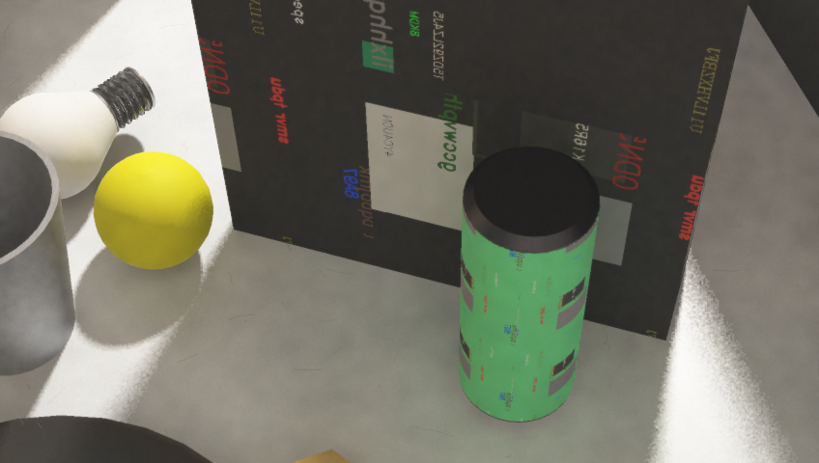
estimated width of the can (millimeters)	51
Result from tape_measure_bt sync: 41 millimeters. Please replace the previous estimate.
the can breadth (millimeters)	41
